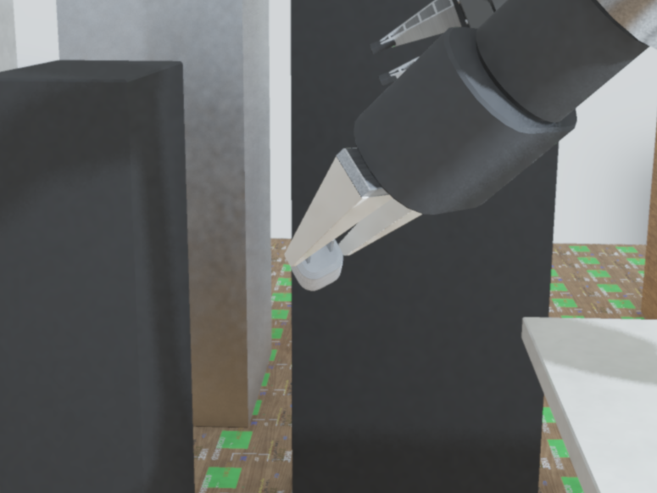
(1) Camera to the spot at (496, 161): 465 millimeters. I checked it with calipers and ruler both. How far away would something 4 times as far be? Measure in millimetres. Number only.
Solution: 1860
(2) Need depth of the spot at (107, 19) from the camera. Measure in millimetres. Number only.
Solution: 2970
